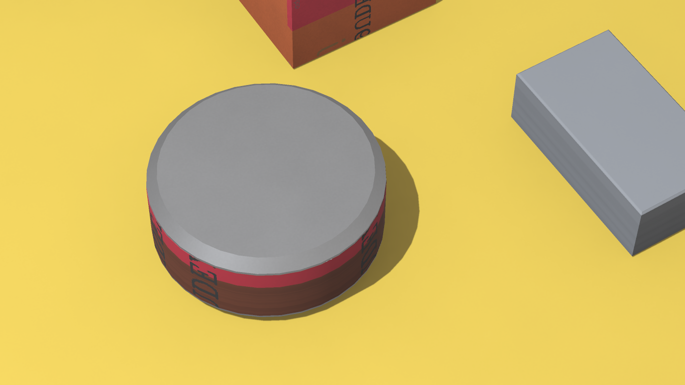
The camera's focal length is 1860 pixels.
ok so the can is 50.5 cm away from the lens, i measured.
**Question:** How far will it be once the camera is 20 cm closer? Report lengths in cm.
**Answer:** 30.5 cm.

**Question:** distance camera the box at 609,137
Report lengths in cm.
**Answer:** Roughly 52.7 cm.

